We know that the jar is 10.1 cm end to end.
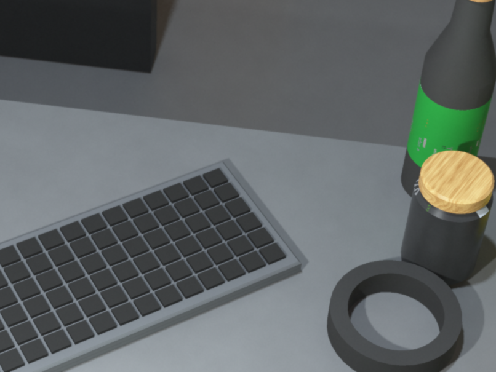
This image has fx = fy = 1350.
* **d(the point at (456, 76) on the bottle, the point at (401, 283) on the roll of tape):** 17.2 cm
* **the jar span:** 10.1 cm
